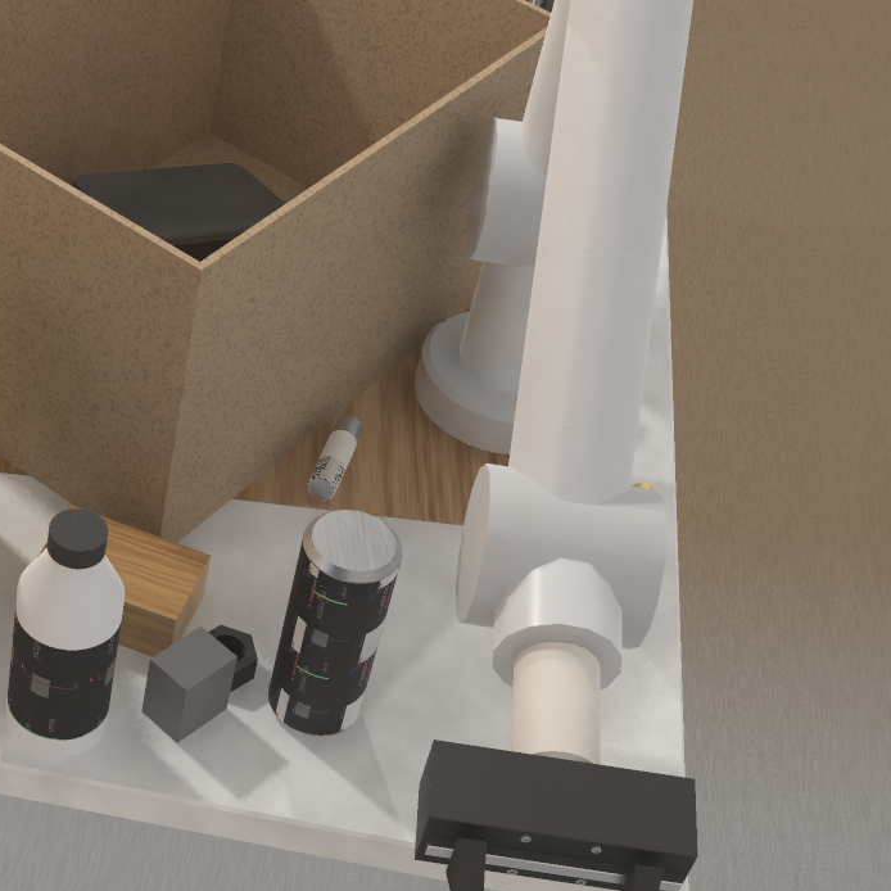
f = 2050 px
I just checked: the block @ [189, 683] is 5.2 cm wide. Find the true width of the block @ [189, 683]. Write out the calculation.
Actual size ~ 5.2 cm, as given
No estimate is needed, so the answer is 5.2 cm.
